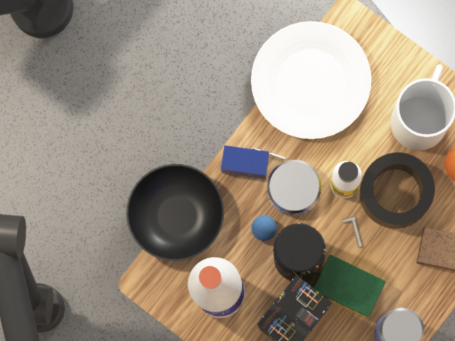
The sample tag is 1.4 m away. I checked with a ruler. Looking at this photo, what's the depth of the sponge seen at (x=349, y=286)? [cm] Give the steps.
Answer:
Physical size ≈ 9.5 cm
Edges: (321, 273), (377, 300)
Size in pixels = √((377 - 321)² + (300 - 273)²) = 62 px
Focal length ≈ 1290 px
Depth = focal length × physical size / size in pixels = 1290 × 9.5 / 62 = 197.7 cm
